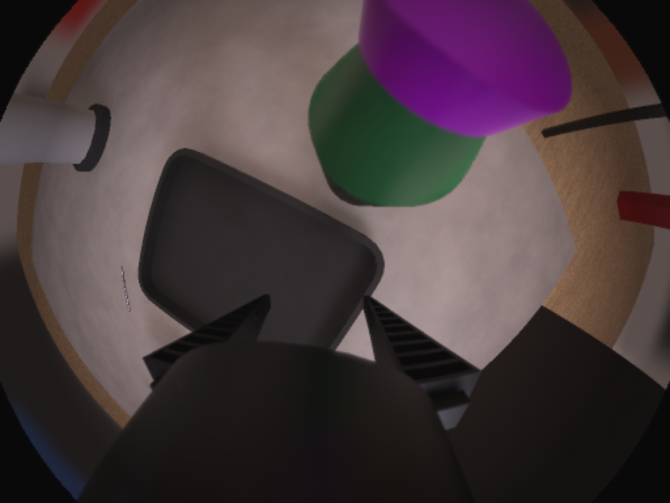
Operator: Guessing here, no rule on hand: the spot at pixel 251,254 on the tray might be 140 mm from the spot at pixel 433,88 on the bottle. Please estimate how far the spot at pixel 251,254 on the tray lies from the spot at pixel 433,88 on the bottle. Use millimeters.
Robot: 167 mm.
